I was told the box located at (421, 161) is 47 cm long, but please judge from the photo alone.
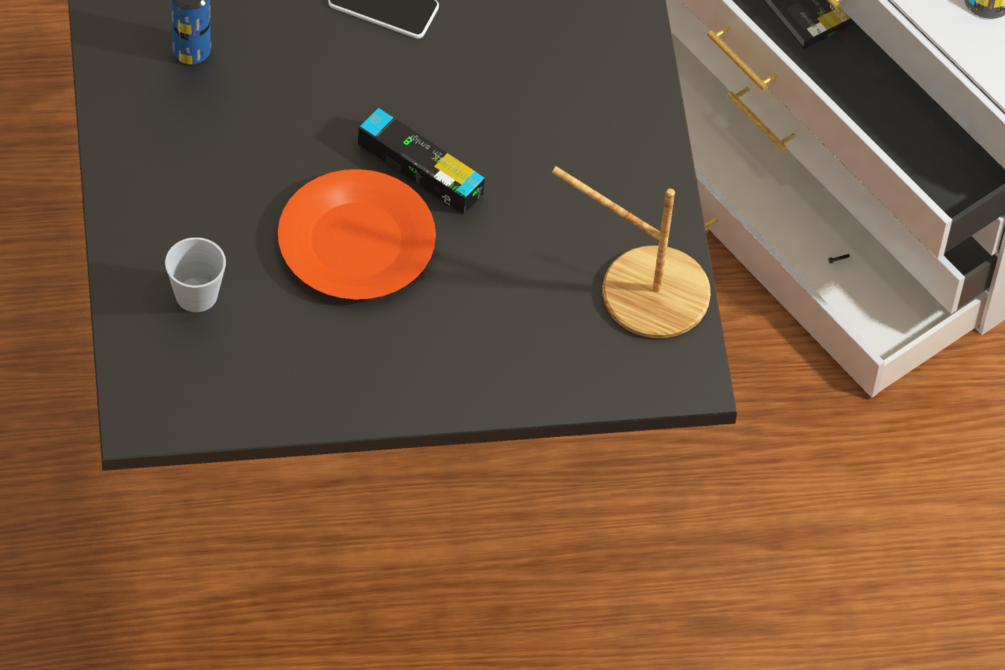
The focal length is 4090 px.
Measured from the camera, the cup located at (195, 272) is 550 cm away.
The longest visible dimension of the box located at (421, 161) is 19 cm.
